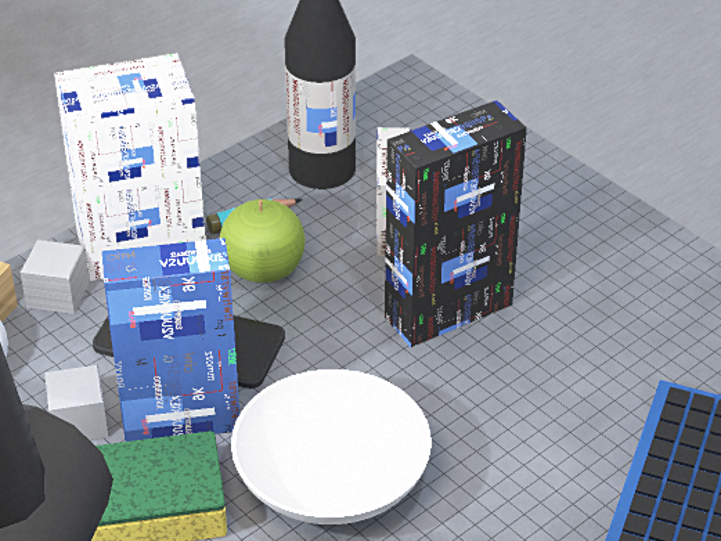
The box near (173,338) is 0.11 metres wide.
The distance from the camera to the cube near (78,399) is 1.61 metres.
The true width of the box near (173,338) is 0.11 metres.
